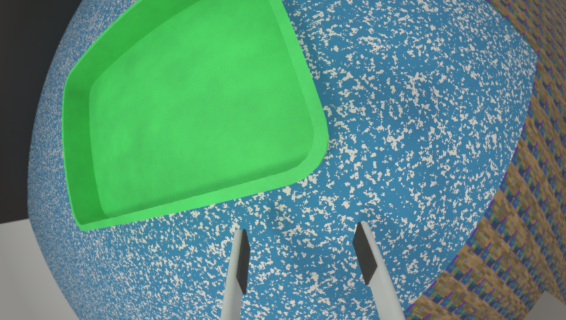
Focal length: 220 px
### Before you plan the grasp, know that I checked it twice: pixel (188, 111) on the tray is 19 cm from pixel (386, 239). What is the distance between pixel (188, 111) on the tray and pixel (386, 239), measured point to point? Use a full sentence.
In the real scene, pixel (188, 111) on the tray and pixel (386, 239) are separated by 19 cm, point to point.

